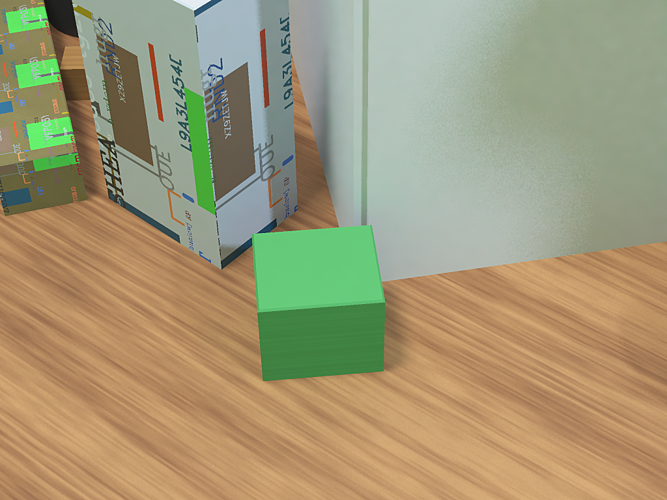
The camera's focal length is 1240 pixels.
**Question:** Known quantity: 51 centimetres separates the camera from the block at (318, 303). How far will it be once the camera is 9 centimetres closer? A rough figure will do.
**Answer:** 42 centimetres

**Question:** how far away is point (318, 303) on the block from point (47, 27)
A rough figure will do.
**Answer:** about 27 centimetres

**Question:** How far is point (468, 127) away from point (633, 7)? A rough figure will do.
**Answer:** about 8 centimetres

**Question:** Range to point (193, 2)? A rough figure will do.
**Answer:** about 49 centimetres

